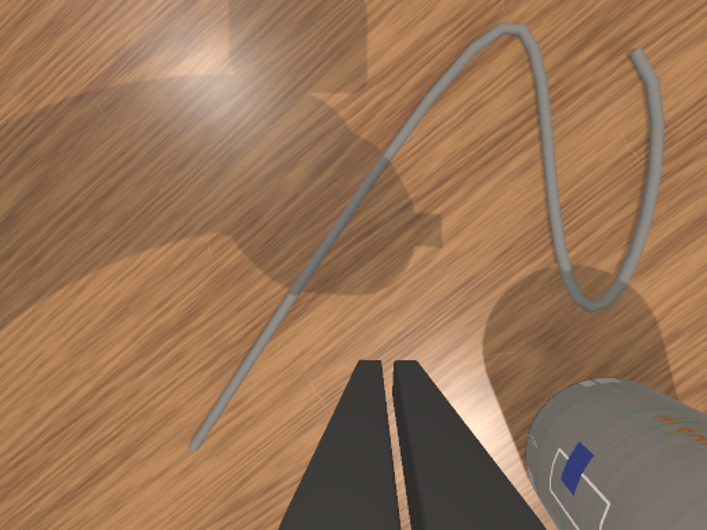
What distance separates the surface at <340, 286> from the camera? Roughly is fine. 19 cm.
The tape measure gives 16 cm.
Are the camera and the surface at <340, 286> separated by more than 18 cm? No.
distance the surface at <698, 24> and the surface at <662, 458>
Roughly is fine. 16 cm.
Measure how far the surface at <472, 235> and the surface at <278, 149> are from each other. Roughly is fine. 9 cm.
